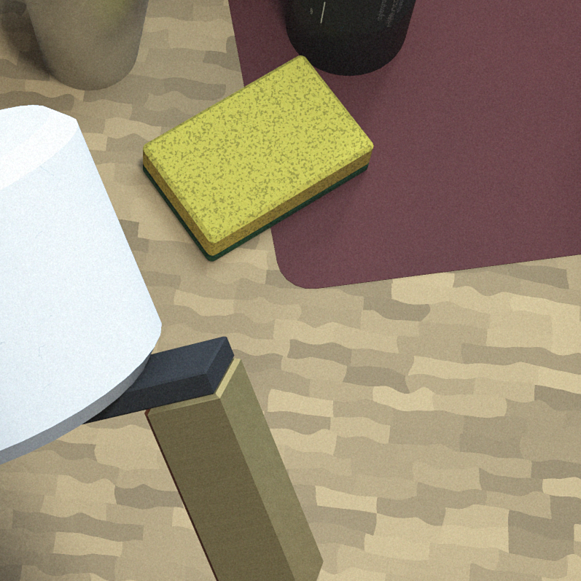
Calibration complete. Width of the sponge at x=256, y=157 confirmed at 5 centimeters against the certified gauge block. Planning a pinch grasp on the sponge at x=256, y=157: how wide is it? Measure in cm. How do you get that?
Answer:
Actual size: about 5.0 cm (given)
There's nothing to calculate: the width is 5.0 cm.
